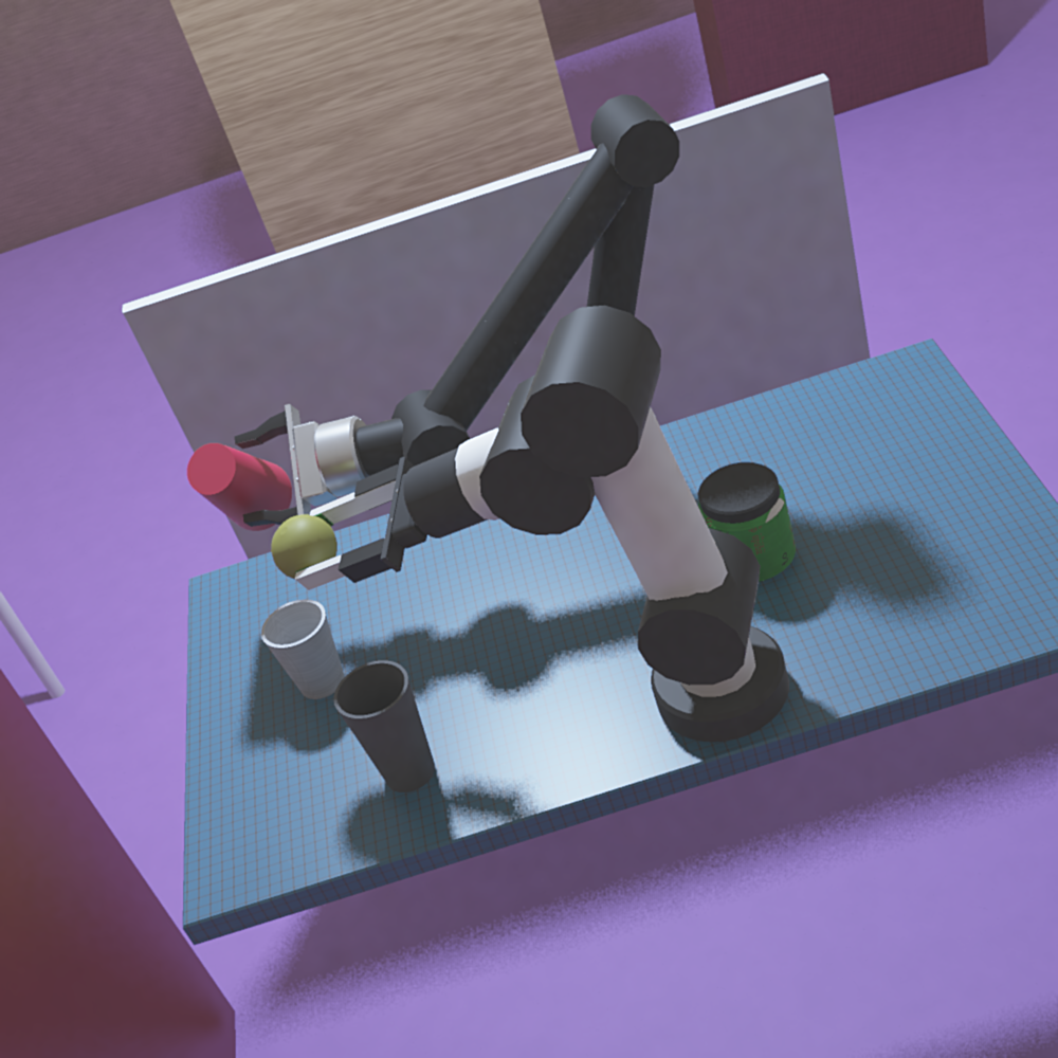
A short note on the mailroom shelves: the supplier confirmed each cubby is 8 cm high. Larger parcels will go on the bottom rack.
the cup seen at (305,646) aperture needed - 6 cm.
